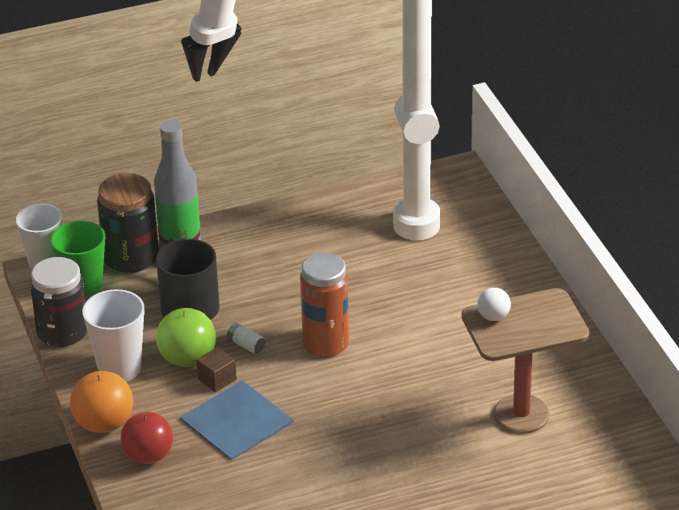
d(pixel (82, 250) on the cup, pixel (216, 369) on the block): 1 foot
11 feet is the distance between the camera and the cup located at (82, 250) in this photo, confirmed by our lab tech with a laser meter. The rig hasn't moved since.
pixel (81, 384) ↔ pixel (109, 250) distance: 1 foot
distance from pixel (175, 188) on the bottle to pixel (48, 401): 3 feet
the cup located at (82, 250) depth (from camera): 11 feet
